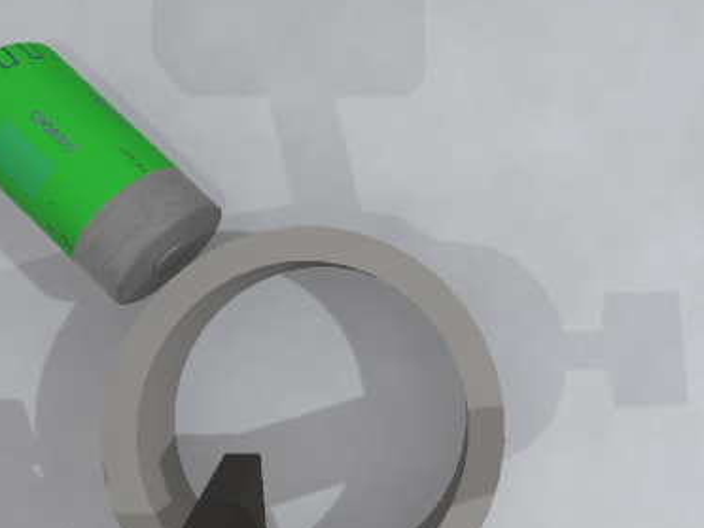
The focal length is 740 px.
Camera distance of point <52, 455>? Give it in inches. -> 8.1 inches
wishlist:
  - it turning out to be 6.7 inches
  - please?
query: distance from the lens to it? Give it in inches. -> 8.1 inches
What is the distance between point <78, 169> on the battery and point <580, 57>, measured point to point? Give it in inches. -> 5.1 inches
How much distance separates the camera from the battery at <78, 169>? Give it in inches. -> 6.9 inches
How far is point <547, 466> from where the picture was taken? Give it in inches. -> 7.4 inches
